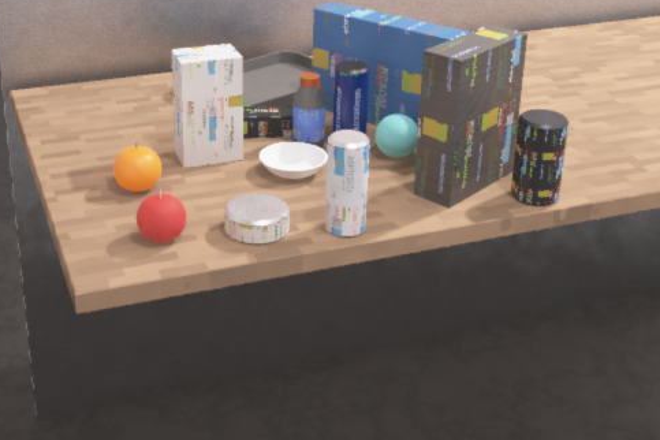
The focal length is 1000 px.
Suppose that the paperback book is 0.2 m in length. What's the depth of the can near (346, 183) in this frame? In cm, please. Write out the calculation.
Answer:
Physical size ≈ 14.0 cm
Opposite edges: (344, 237), (349, 130)
Apparent size = √((349 - 344)² + (237 - 130)²) = 107 px
Distance from the camera = focal length × physical size / apparent size = 1000 × 14.0 / 107 = 130.8 cm
